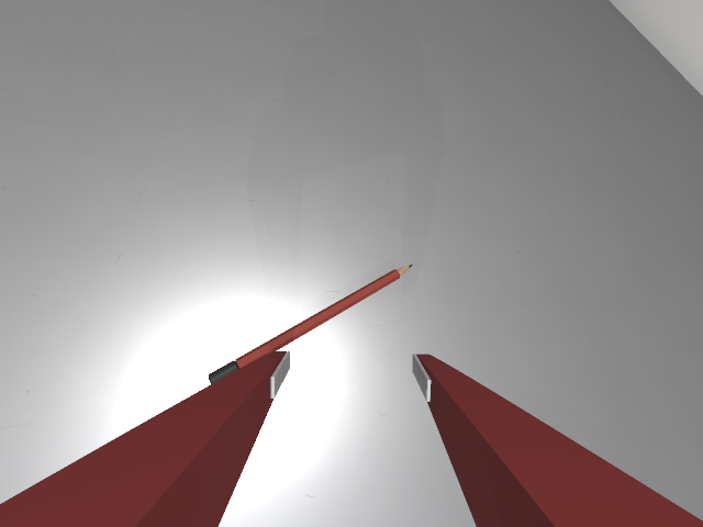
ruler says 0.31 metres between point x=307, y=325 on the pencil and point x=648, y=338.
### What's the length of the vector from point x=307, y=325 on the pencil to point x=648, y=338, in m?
0.31 metres

